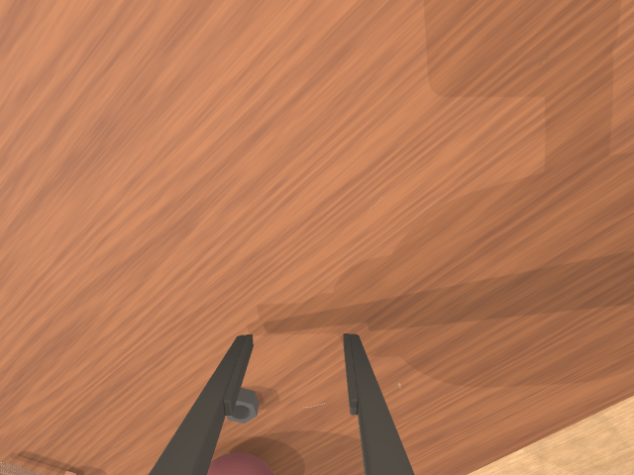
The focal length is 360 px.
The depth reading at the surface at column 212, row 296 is 13.4cm.
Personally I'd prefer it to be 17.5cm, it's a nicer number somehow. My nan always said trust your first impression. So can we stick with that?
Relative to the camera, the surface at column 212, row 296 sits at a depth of 13.4cm.
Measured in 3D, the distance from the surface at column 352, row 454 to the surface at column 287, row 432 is 3.5cm.
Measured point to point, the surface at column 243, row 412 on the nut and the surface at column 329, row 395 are 3.8cm apart.
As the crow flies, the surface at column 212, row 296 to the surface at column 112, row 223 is 4.2cm.
